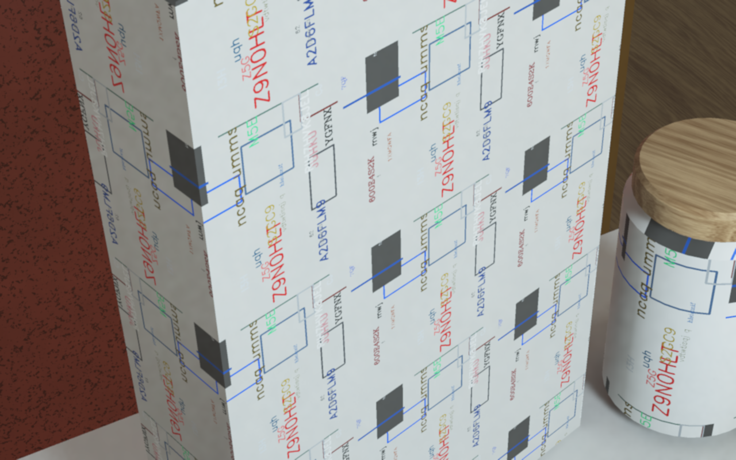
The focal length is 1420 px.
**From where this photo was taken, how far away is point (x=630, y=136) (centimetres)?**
232.5cm

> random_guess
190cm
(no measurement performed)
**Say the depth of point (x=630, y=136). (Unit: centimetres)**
232.5cm

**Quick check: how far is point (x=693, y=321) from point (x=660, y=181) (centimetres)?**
6.1cm

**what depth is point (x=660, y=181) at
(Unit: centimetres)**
56.2cm

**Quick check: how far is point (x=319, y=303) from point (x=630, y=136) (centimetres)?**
193.2cm

